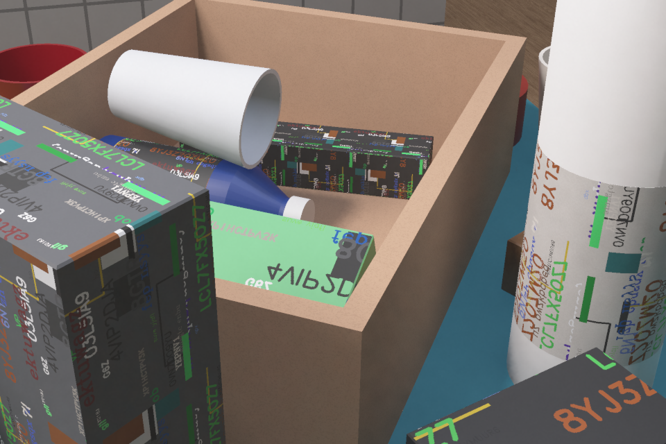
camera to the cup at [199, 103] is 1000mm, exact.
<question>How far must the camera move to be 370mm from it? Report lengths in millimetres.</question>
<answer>630mm.</answer>
